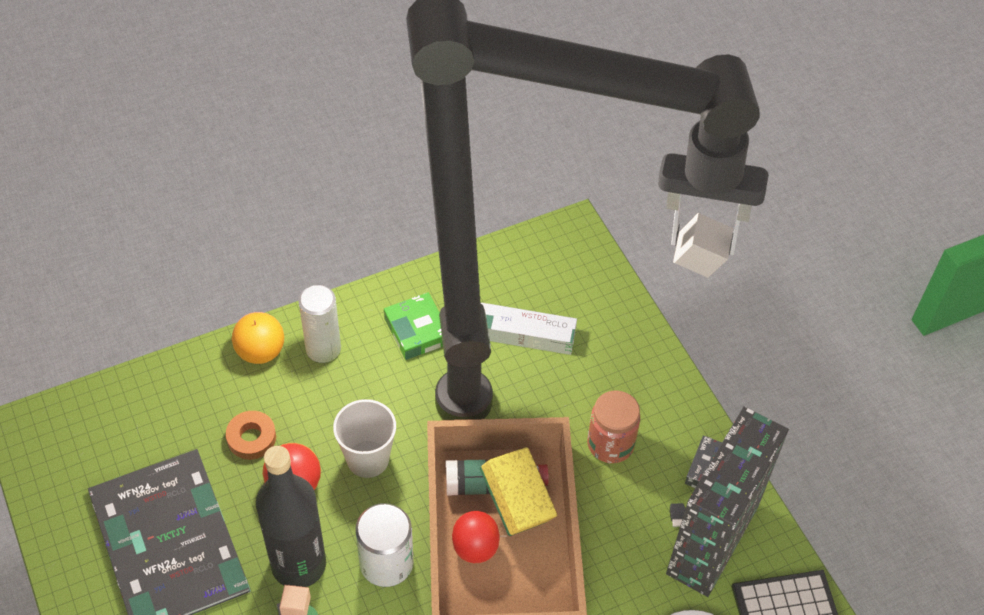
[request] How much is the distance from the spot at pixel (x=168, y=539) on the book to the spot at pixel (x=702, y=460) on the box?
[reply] Estimated: 0.76 meters.
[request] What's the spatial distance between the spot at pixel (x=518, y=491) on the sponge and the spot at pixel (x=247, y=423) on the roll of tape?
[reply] approx 0.42 meters
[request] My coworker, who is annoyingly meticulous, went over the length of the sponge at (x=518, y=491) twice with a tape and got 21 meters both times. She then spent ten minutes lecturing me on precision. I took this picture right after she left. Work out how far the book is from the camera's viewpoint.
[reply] That's 1.94 meters.
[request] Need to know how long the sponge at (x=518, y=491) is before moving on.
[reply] That 21 meters doesn't fit this picture. I'd estimate 0.11 meters.
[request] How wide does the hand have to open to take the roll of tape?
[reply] Close to 0.07 meters.
